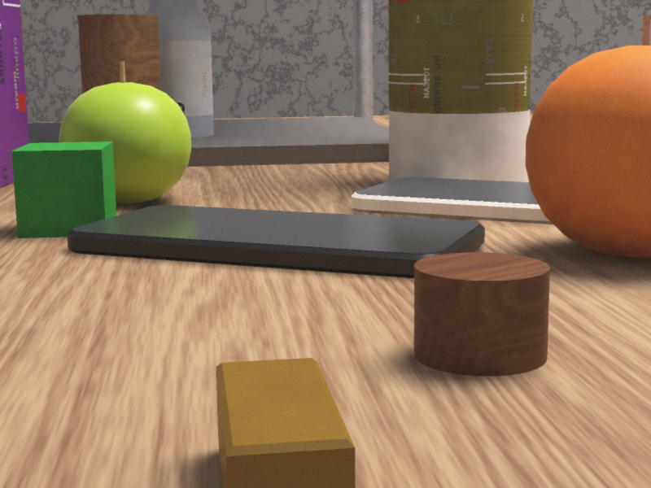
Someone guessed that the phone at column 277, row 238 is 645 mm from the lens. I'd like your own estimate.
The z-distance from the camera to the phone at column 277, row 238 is 358 mm.
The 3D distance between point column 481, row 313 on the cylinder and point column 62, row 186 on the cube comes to 230 mm.
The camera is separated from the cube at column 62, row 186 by 407 mm.
